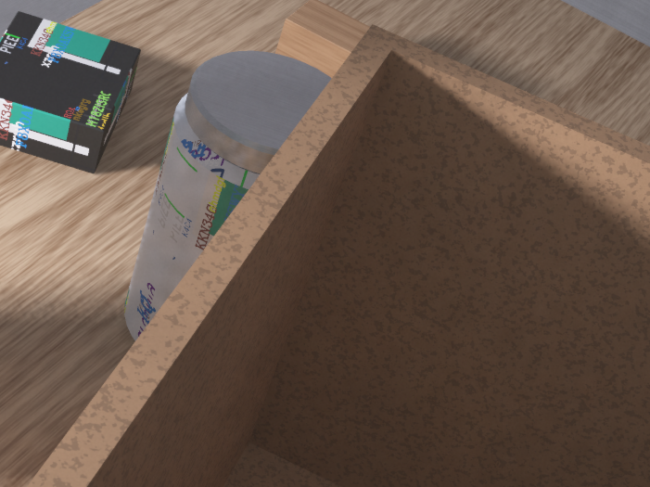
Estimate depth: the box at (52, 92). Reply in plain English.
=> The camera is 77.5 cm from the box at (52, 92).
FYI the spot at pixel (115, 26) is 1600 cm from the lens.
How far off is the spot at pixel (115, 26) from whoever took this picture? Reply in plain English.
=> That 1600 cm doesn't fit this picture. I'd estimate 89.6 cm.
